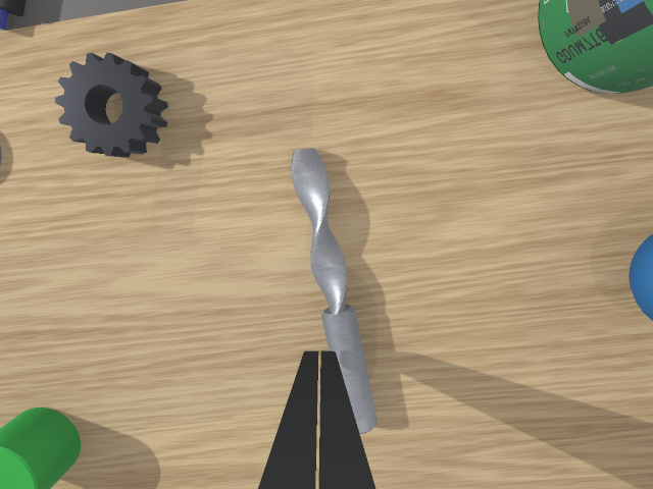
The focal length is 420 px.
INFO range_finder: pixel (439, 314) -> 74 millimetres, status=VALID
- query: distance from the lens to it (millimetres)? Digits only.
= 74
